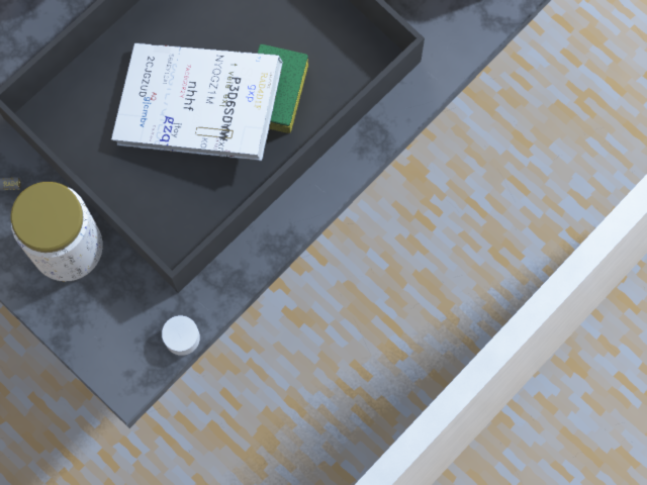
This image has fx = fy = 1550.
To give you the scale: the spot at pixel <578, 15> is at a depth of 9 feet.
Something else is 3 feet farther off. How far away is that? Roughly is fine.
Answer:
It works out to 12 feet.
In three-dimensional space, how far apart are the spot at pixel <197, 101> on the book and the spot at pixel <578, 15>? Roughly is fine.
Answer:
Straight line: 4 feet.
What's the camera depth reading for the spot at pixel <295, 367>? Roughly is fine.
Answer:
The depth is 8 feet.
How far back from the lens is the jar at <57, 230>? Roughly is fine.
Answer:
It's 6 feet away.
